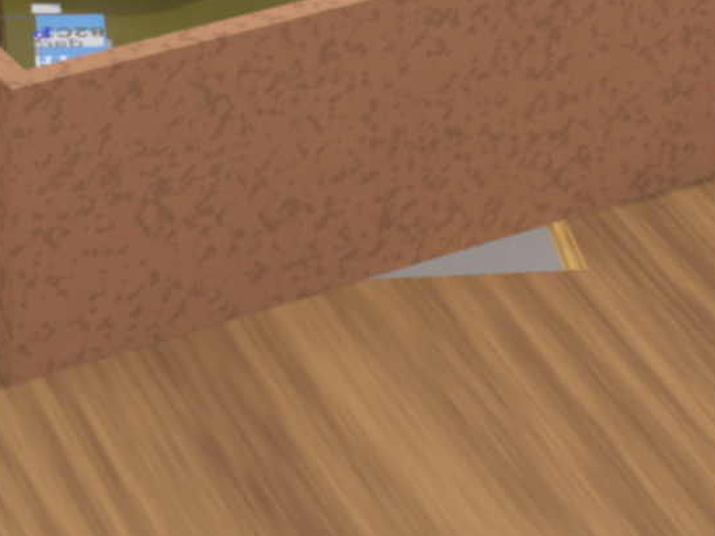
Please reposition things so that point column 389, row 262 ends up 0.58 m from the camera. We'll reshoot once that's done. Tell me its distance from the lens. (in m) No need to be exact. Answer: 0.78 m
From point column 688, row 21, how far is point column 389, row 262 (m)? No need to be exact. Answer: 0.09 m
